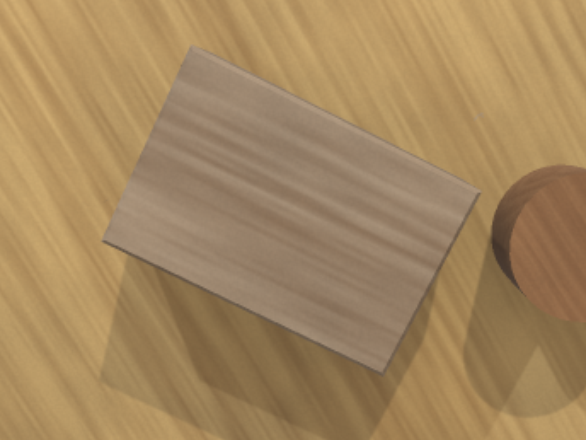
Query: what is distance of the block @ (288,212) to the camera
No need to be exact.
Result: 18 cm
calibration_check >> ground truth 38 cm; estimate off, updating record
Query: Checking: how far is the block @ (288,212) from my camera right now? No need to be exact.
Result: 38 cm
